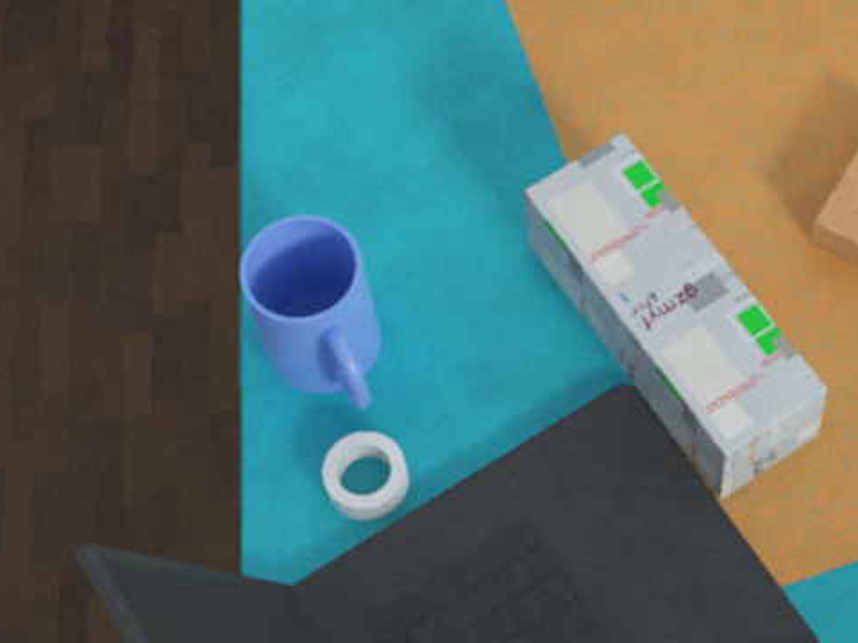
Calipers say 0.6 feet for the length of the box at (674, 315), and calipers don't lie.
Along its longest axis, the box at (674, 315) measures 0.6 feet.
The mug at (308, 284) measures 0.2 feet across.
